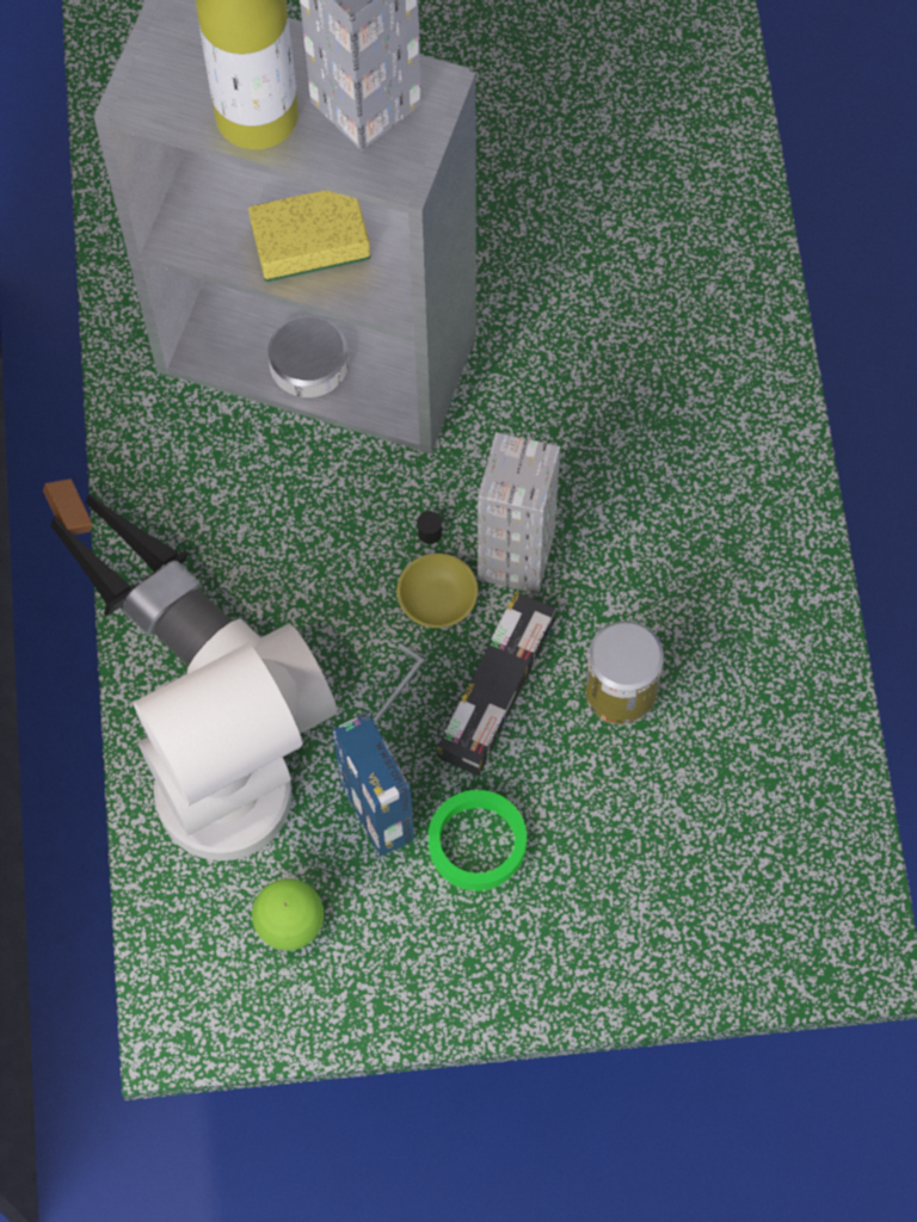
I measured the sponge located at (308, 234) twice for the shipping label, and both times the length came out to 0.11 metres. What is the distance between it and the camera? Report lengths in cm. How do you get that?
Physical size = 11.0 cm (your figure)
Edges: (256, 244), (363, 221)
Size in the image = sqrt((363 - 256)^2 + (244 - 221)^2) = 109 px
Focal length ≈ 2650 px
Depth = focal length * physical size / size in the image = 2650 * 11.0 / 109 = 267.4 cm
